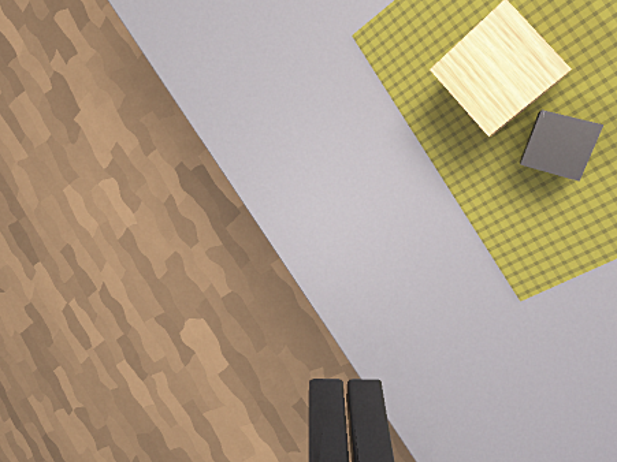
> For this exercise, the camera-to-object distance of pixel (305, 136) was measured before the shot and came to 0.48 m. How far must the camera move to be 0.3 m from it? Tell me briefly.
That comes to 0.18 m.
